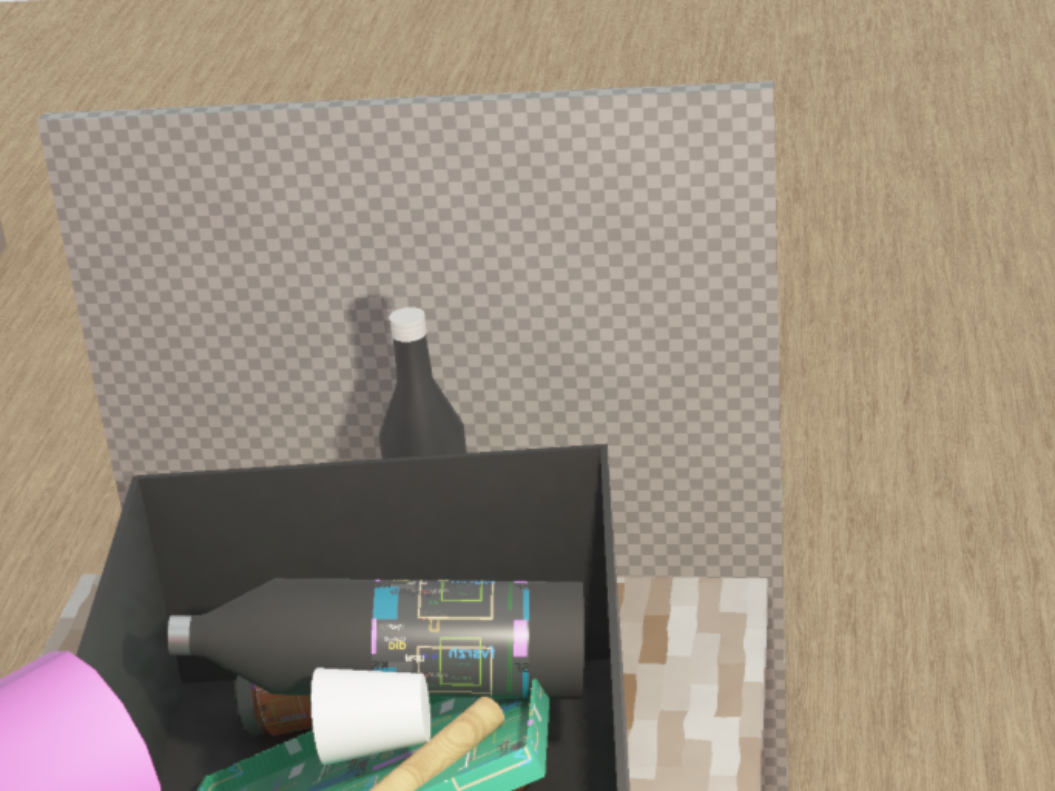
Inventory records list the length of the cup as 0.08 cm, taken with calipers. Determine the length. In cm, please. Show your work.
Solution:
0.08 cm can't be right, so I'll go by the picture.
Distance from the camera ≈ 145.5 cm
Endpoints: (313, 716), (429, 716)
Apparent span = 429 − 313 = 116 px
Focal length ≈ 2060 px
Real span = distance from the camera × apparent span ÷ focal length = 145.5 × 116 ÷ 2060 = 8.2 cm
